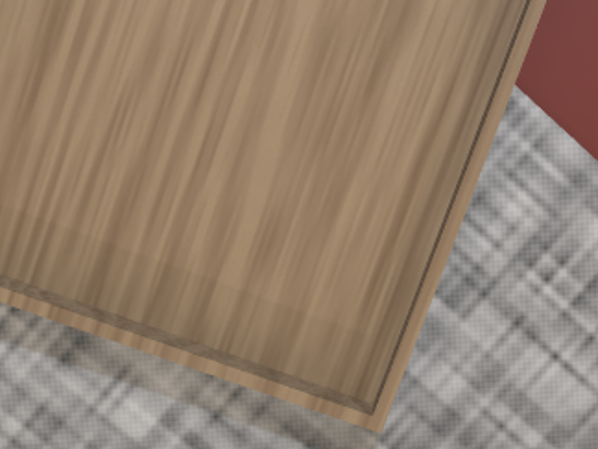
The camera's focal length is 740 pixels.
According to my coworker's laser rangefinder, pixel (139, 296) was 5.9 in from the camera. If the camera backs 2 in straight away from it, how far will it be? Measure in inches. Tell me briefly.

Going by the figure you gave, it's 7.9 in.

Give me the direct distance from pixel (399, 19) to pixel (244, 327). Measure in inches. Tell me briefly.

I get 2.6 in.

